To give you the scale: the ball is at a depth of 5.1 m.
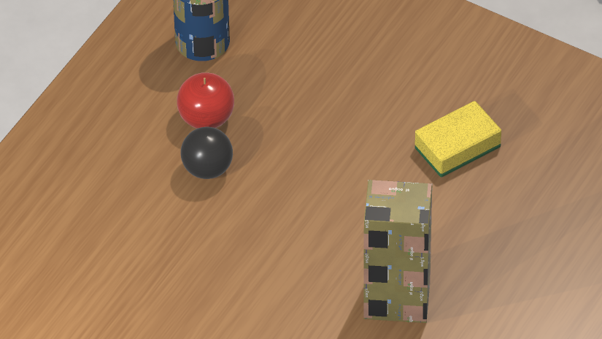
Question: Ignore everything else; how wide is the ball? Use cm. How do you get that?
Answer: Distance from the camera = 510.0 cm (given)
Opposite edges: (181, 153), (232, 153)
Span in the image = 232 - 181 = 51 px
Focal length ~ 3990 px
Physical span = distance from the camera * span in the image / focal length = 510.0 * 51 / 3990 = 6.5 cm
